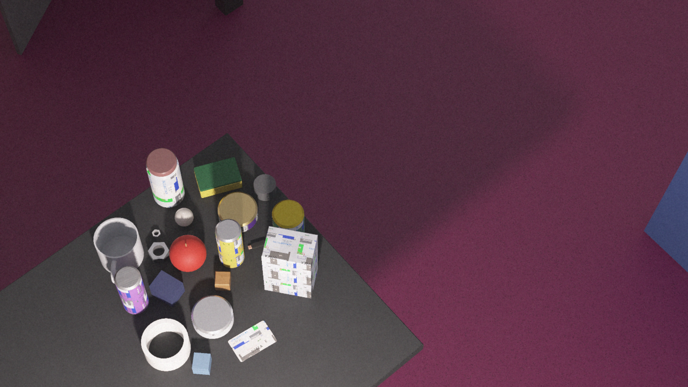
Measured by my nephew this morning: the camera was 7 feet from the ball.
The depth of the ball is 7 feet.
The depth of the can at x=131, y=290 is 7 feet.
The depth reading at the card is 7 feet.
